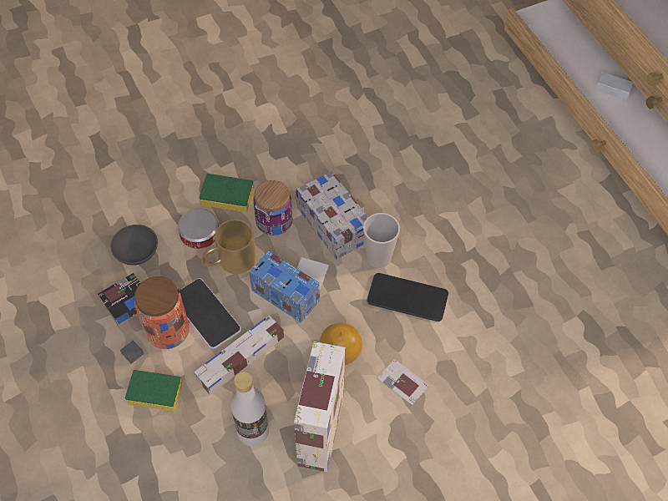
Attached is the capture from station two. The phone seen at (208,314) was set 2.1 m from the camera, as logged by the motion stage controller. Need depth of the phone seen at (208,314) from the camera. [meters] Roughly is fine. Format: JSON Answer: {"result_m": 2.1}
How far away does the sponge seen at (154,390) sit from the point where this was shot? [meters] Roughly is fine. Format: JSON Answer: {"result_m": 2}
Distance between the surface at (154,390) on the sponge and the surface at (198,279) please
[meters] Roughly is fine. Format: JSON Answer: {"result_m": 0.3}
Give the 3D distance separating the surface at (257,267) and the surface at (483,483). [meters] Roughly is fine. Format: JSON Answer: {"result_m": 0.7}
